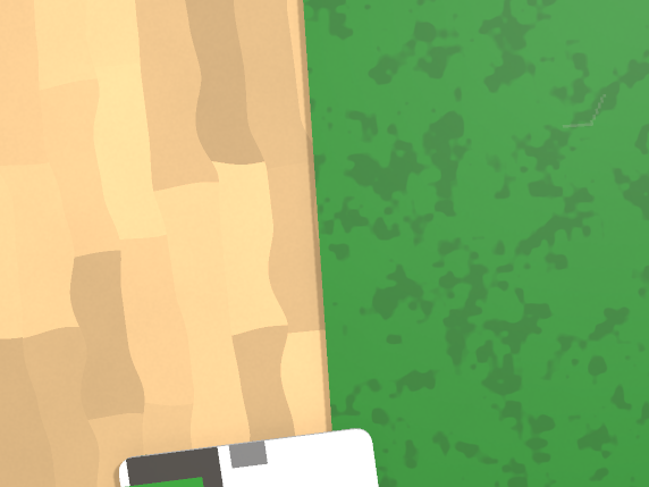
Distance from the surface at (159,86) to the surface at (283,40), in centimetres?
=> 2.7 cm
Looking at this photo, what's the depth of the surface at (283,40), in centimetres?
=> 16 cm
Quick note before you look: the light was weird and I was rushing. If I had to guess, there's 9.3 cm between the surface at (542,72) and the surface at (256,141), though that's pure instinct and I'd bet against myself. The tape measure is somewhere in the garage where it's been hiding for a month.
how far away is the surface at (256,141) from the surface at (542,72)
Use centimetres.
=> 6 cm
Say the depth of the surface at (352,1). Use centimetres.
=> 15.8 cm
